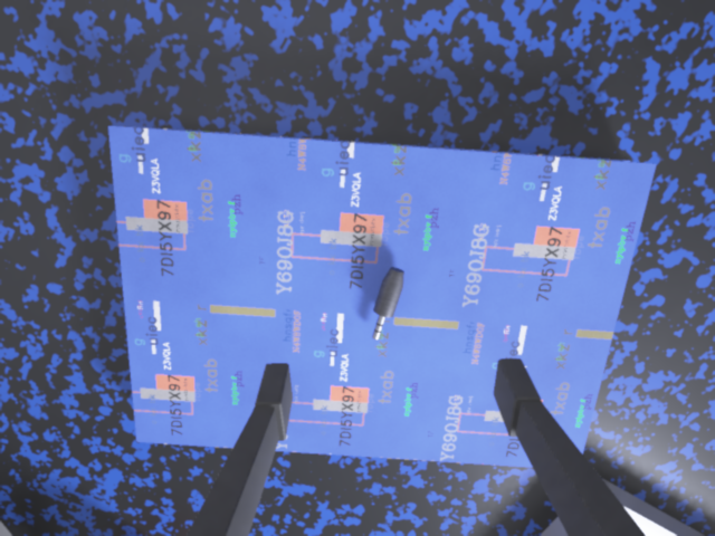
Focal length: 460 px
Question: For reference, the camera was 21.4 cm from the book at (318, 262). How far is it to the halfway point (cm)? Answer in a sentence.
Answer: That would be 10.7 cm.

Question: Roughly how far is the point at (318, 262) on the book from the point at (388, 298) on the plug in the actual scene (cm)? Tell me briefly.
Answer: 3.6 cm

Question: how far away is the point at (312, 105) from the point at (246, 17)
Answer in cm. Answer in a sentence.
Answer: It comes to 4.7 cm.

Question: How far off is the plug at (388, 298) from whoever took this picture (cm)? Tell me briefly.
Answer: 20.8 cm from the camera.

